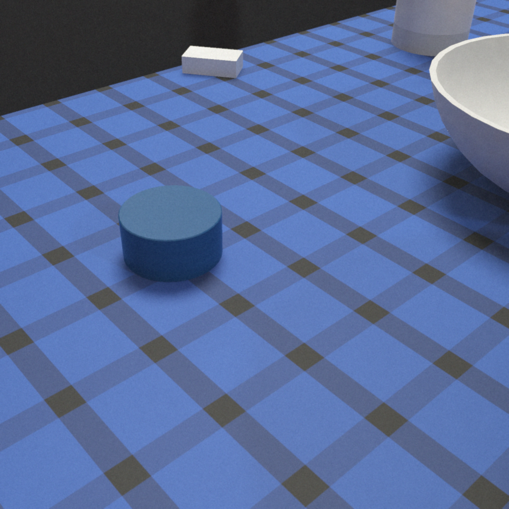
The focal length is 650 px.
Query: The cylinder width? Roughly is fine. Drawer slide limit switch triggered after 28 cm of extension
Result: 4 cm
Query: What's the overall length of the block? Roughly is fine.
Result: 4 cm
